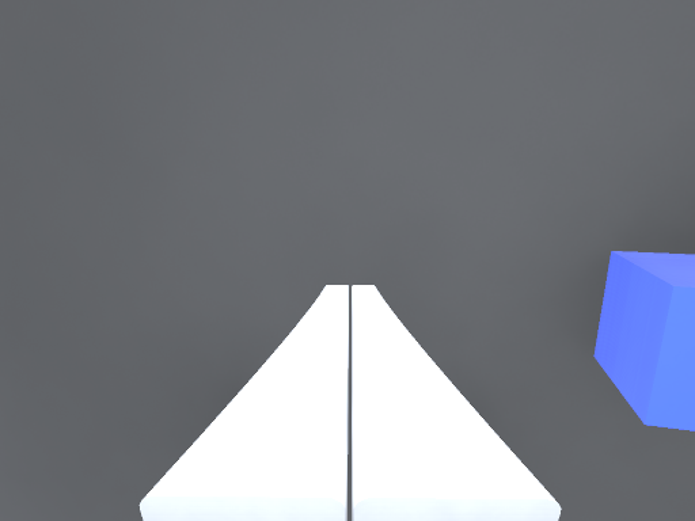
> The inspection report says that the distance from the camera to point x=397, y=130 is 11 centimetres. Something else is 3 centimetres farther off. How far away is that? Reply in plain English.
That would be 14 centimetres.
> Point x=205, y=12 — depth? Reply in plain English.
Along the camera's viewing axis, point x=205, y=12 is 11 centimetres out.
